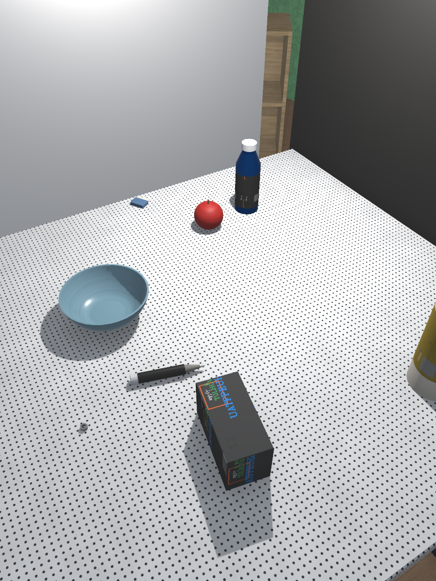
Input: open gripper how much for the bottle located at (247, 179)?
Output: 49 millimeters
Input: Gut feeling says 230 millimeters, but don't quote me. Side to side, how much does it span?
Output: 49 millimeters
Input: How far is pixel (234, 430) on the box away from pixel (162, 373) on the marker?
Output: 177 millimeters
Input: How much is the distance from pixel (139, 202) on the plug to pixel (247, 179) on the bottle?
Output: 248 millimeters
